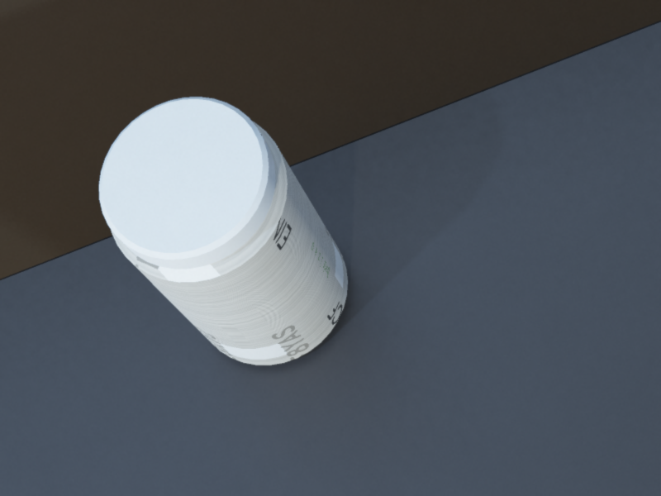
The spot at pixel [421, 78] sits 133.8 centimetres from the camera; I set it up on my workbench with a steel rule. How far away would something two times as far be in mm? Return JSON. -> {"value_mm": 2676}
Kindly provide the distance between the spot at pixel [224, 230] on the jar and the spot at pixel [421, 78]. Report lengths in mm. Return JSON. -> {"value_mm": 803}
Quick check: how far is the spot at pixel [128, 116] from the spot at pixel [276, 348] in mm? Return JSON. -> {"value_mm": 618}
